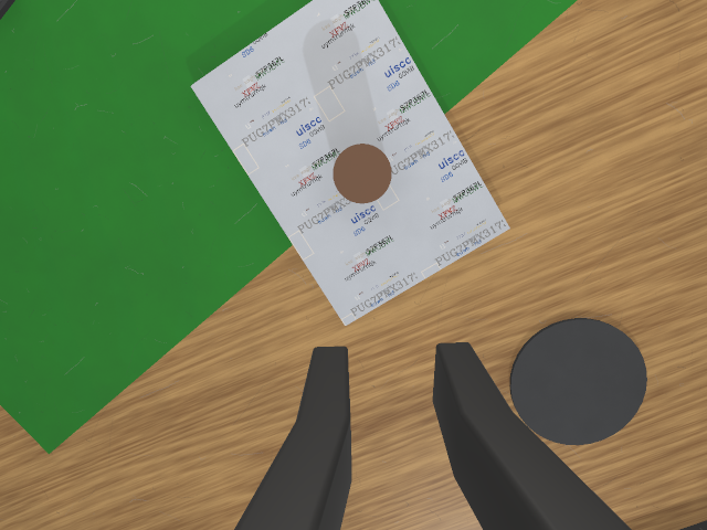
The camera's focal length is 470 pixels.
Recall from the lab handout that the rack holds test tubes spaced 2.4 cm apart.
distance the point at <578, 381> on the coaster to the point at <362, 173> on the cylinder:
23.2 cm
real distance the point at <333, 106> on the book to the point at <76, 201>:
20.7 cm
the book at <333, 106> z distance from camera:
32.8 cm
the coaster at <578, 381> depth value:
36.1 cm
